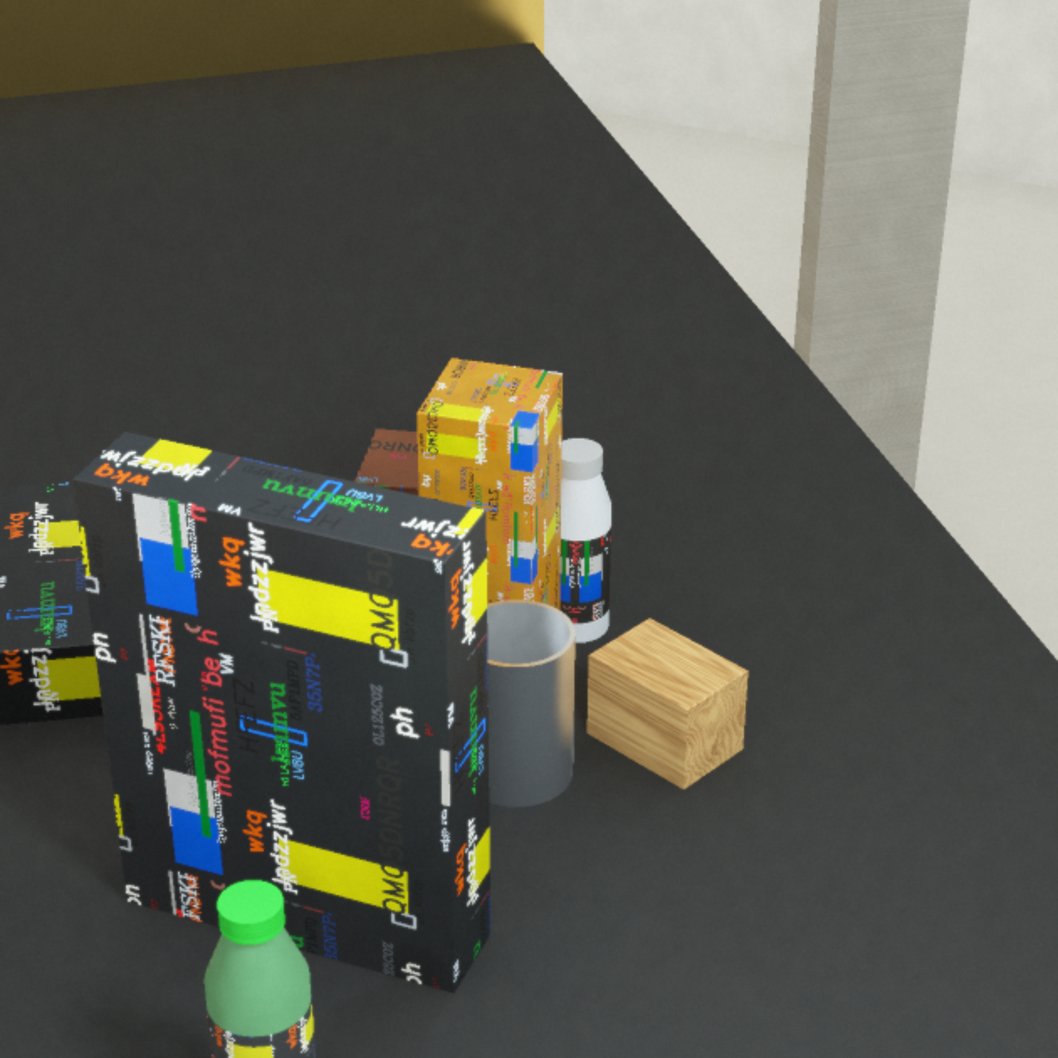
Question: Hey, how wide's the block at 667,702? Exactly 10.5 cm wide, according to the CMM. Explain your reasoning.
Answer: Actual span ≈ 10.5 cm (as stated)
So the width is 10.5 cm.
